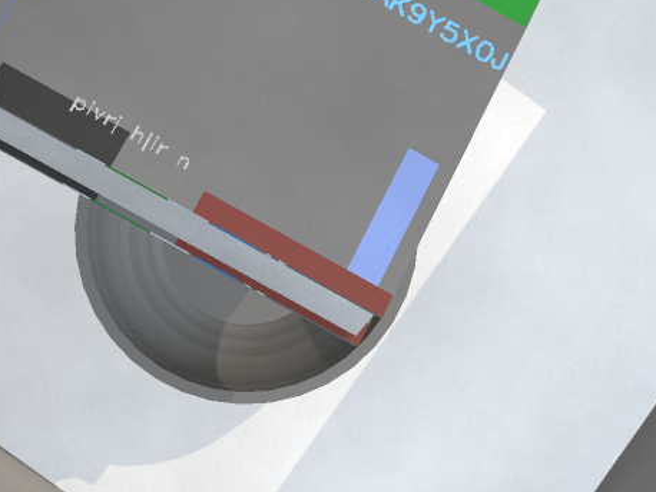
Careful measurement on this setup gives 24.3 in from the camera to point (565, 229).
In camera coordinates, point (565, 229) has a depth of 24.3 in.
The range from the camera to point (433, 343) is 24.2 in.
